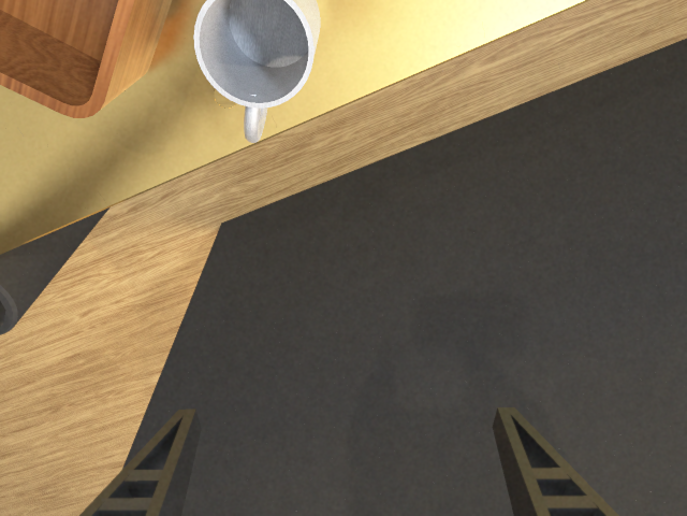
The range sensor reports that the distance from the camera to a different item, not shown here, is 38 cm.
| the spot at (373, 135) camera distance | 104 cm |
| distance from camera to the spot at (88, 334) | 136.1 cm |
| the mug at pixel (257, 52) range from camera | 36.7 cm |
